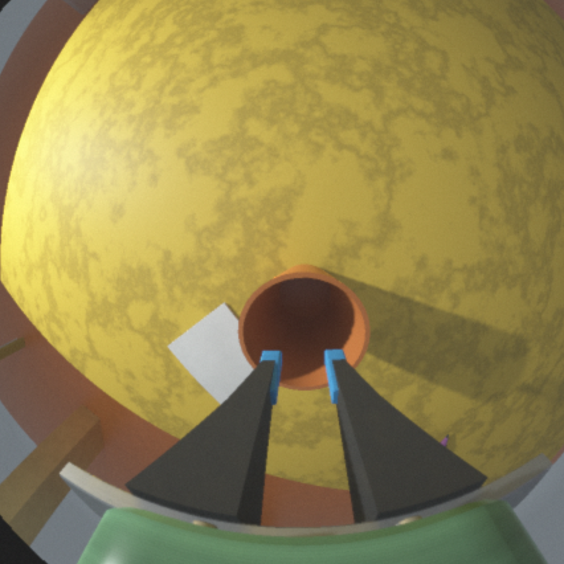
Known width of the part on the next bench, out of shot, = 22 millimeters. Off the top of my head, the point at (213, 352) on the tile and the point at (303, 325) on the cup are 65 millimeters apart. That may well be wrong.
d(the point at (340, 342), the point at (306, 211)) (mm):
120
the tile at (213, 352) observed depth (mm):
258
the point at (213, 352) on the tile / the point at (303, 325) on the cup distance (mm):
109
